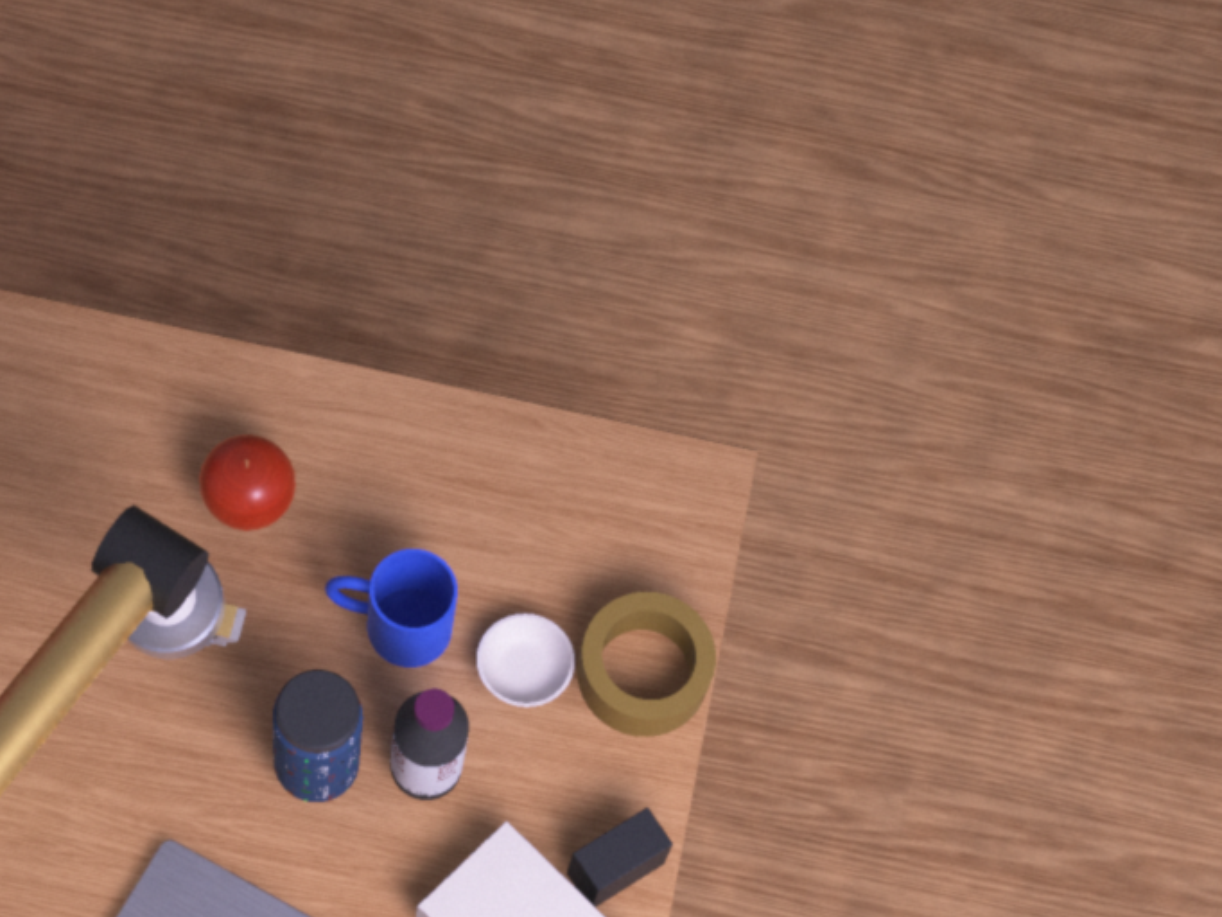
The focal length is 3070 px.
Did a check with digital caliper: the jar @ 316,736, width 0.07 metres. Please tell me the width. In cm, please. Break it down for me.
True size ≈ 7.0 cm (from the question)
So the width is 7.0 cm.
